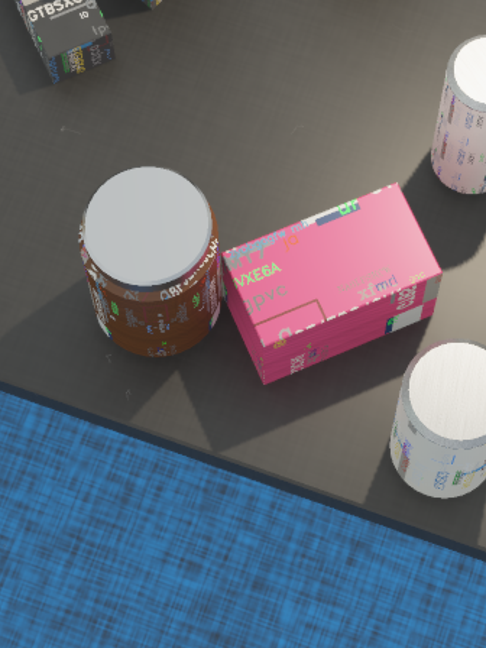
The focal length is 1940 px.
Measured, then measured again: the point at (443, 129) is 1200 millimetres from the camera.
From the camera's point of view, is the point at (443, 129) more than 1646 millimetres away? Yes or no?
No
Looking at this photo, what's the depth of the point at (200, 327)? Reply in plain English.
Depth: 1204 millimetres.
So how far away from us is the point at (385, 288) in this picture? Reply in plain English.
1160 millimetres from the camera.
